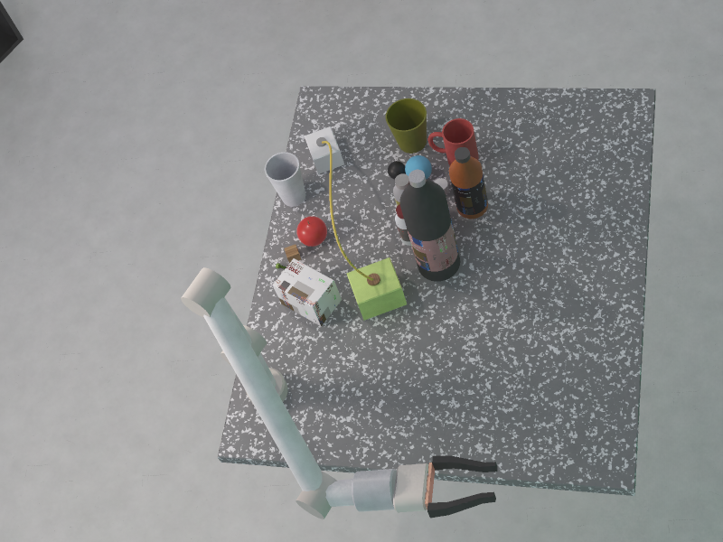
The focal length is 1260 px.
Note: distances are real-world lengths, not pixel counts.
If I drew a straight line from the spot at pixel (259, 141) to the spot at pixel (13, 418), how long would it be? about 1.12 m
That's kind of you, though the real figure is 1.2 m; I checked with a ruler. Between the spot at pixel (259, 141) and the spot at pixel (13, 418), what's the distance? 1.2 m
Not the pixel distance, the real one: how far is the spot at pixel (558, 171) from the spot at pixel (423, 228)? about 0.44 m
